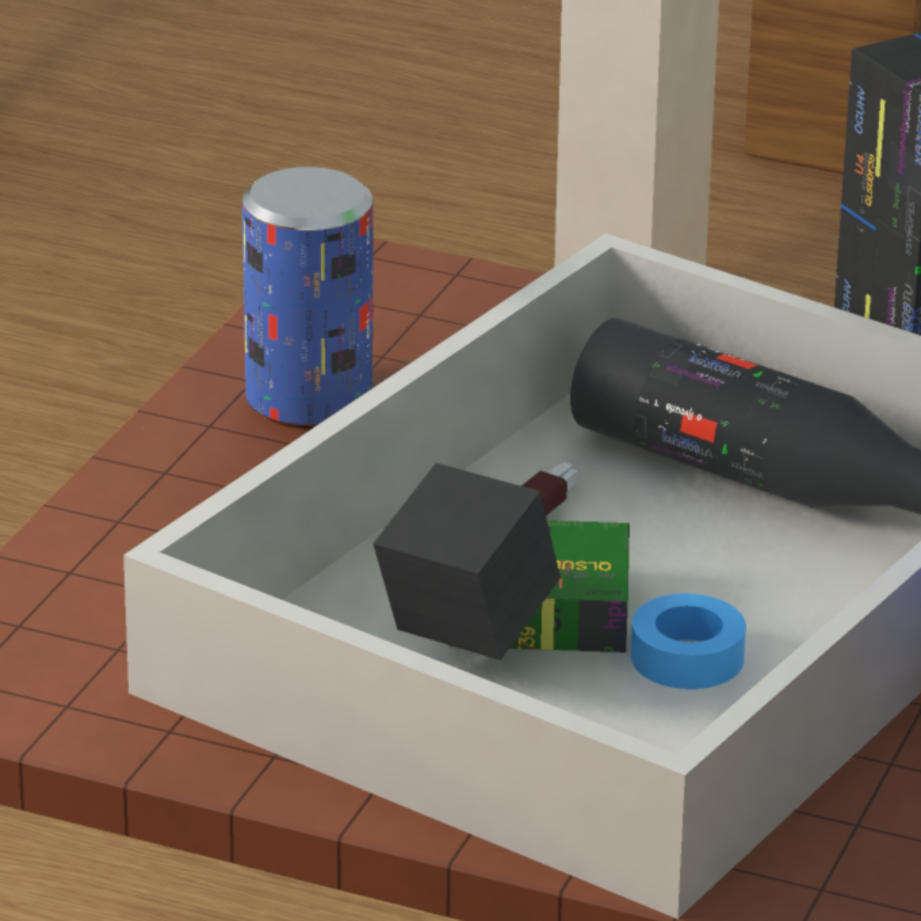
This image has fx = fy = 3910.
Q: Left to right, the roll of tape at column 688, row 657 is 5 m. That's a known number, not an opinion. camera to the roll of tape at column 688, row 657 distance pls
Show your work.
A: 5 m can't be right, so I'll go by the picture.
True span ~ 5.3 cm
Opposite edges: (631, 641), (744, 641)
Apparent span = 744 - 631 = 113 px
Depth = focal length * true span / apparent span = 3910 * 5.3 / 113 = 183.4 cm
